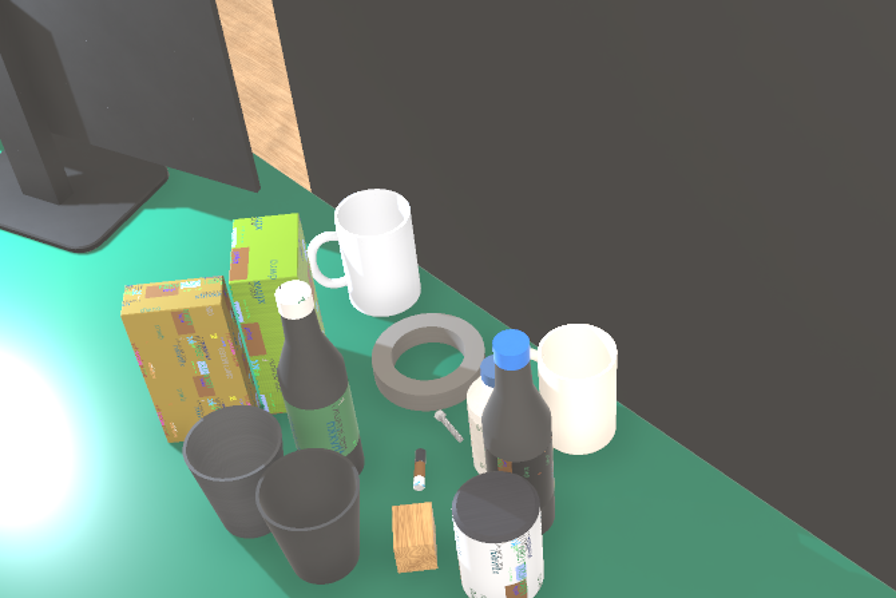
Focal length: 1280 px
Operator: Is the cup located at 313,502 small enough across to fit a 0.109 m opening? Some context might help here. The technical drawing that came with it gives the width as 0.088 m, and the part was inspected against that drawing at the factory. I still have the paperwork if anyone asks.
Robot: Yes.
